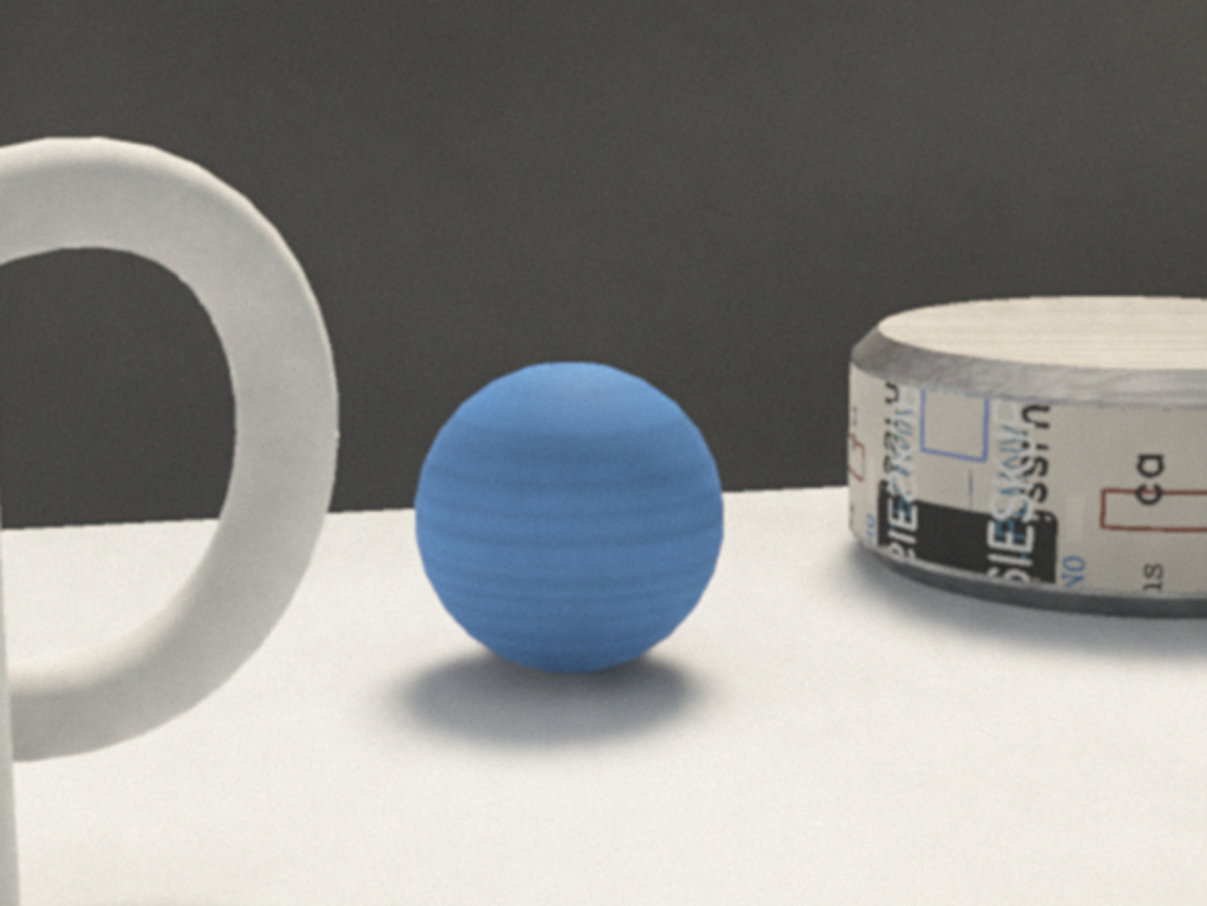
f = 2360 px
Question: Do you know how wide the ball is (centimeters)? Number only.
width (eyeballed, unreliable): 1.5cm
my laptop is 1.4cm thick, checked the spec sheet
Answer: 3.8

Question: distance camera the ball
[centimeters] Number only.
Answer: 28.4

